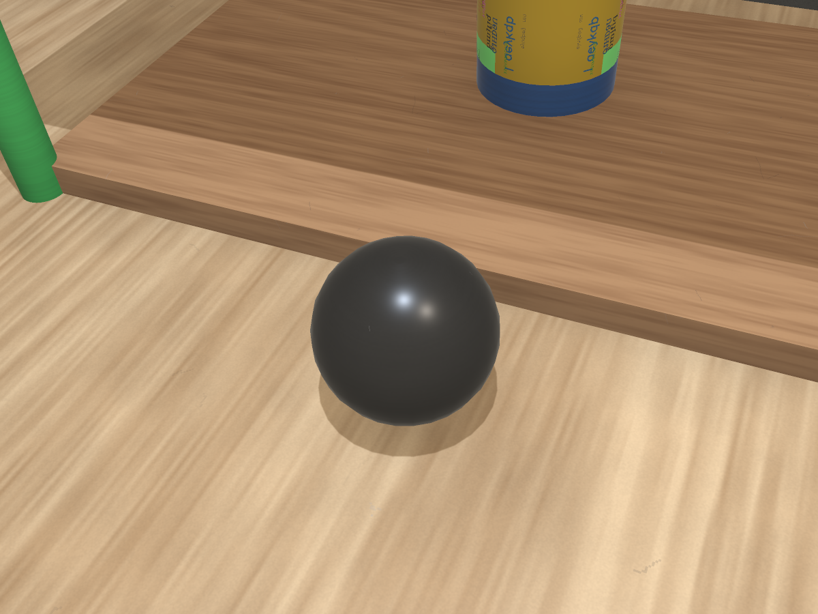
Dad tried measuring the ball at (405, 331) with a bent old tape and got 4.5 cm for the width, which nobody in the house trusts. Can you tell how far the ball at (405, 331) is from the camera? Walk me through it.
Physical size ≈ 5.4 cm
Edges: (330, 387), (480, 274)
Size in the image = √((480 - 330)² + (387 - 274)²) = 188 px
Focal length ≈ 830 px
Depth = focal length × physical size / size in the image = 830 × 5.4 / 188 = 23.8 cm
